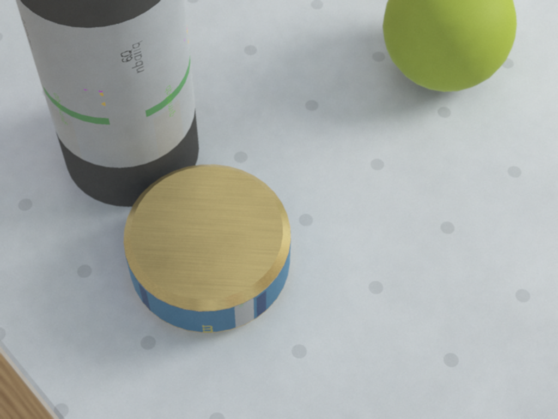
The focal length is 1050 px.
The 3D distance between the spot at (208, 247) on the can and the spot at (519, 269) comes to 0.17 m.
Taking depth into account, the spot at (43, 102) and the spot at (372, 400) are 0.26 m apart.
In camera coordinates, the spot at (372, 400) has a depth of 0.52 m.
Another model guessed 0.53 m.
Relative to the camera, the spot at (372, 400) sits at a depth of 0.52 m.
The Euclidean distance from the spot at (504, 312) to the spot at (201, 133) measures 0.2 m.
